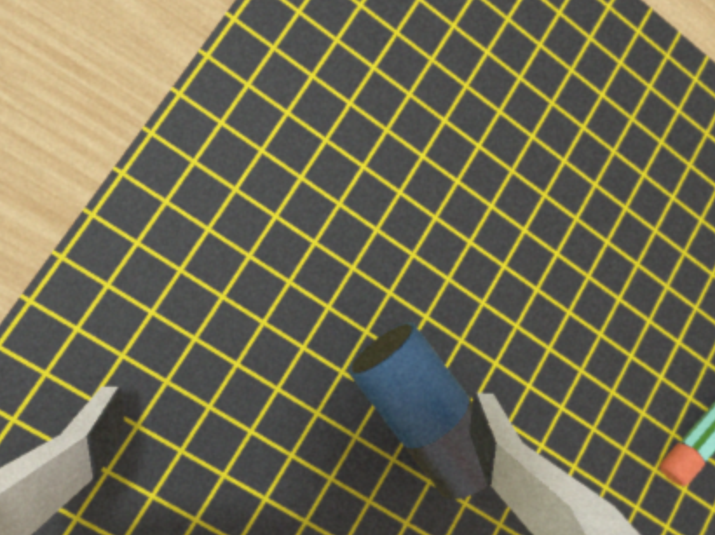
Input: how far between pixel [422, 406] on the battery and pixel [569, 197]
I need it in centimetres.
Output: About 9.9 centimetres
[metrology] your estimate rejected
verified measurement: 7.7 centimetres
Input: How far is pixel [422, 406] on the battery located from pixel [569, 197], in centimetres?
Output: 7.7 centimetres
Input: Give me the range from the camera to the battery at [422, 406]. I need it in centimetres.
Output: About 13.5 centimetres
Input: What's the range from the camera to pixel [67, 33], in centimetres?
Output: About 13.4 centimetres
